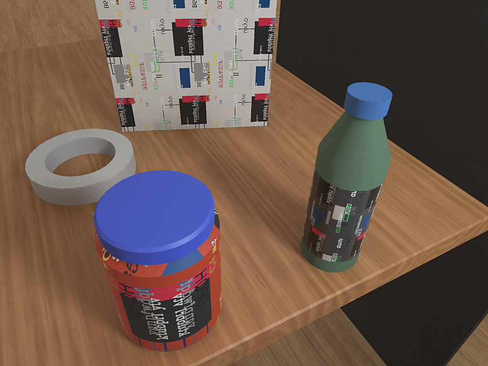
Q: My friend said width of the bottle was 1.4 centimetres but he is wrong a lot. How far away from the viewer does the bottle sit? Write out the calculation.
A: Real size ≈ 5.2 cm
Endpoints: (315, 165), (381, 187)
Size in the image = √((381 − 315)² + (187 − 165)²) = 70 px
Focal length ≈ 380 px
Depth = focal length × real size ÷ size in the image = 380 × 5.2 ÷ 70 = 28.2 cm
